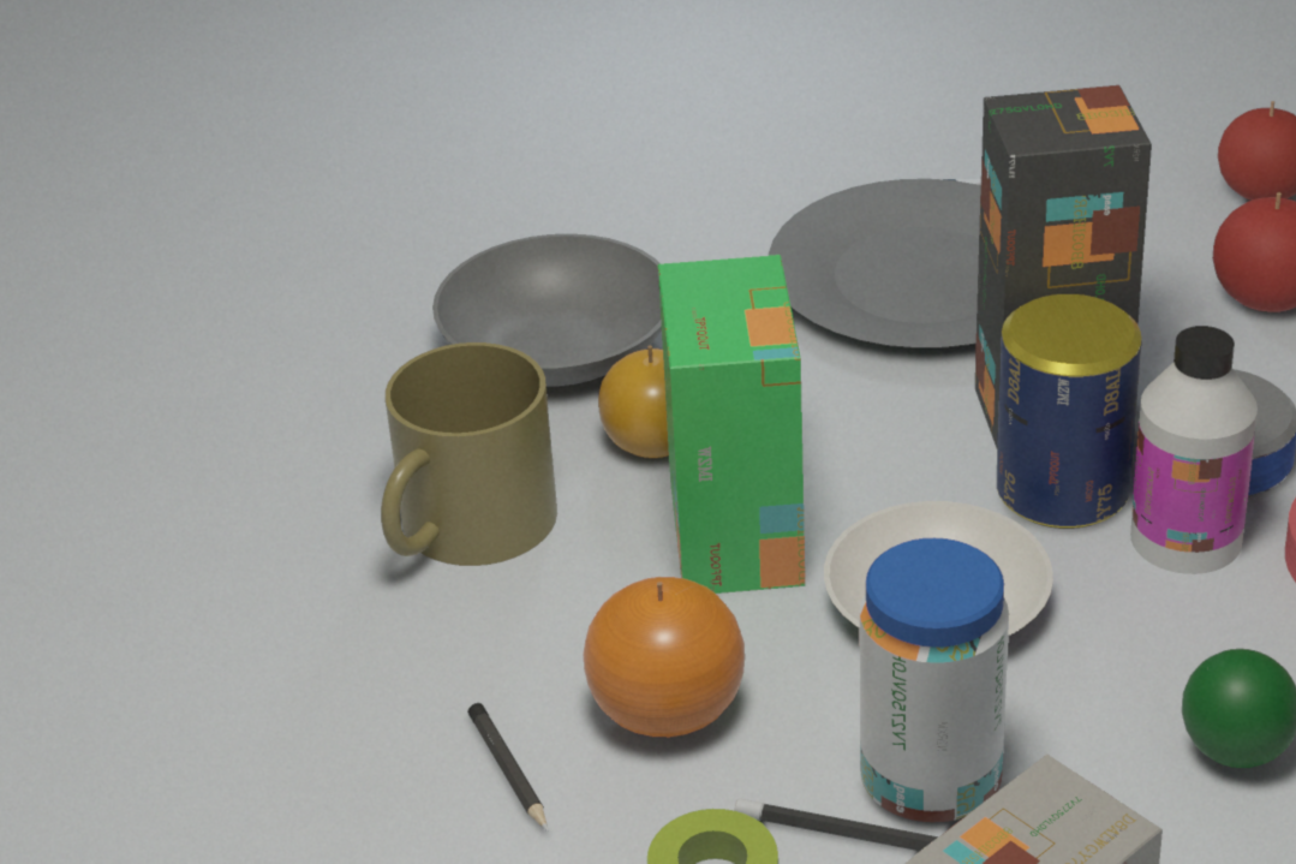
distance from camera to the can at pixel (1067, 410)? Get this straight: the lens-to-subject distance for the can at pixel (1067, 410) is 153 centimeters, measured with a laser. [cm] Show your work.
Distance ~ 153.0 cm (from the question)
There's nothing to calculate: the depth is 153.0 cm.
